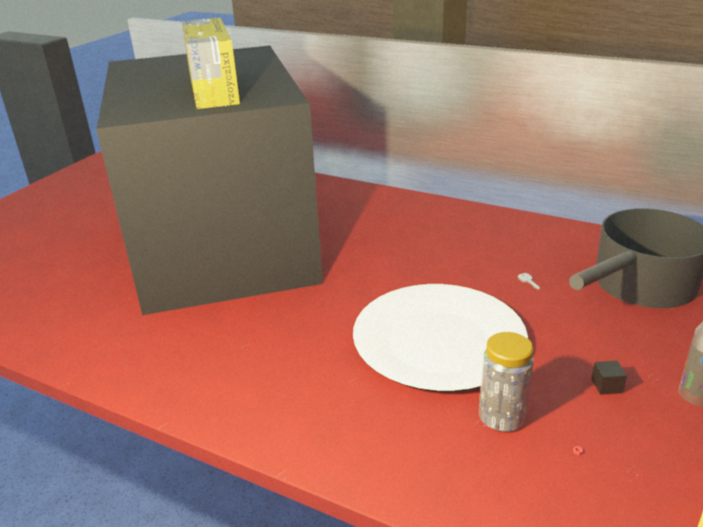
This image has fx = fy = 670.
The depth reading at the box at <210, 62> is 0.979 m.
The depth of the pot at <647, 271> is 1.052 m.
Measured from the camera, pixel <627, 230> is 1.19 m away.
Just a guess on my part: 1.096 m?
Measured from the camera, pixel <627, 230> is 1.19 m away.
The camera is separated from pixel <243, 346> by 1.038 m.
